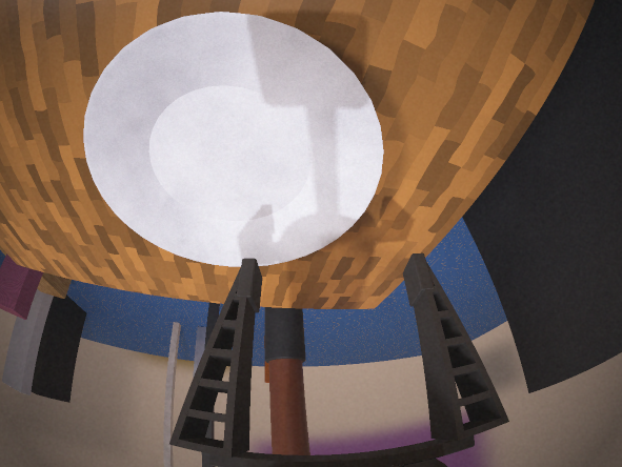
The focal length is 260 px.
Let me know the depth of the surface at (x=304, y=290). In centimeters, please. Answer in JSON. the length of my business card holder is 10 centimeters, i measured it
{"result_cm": 29.5}
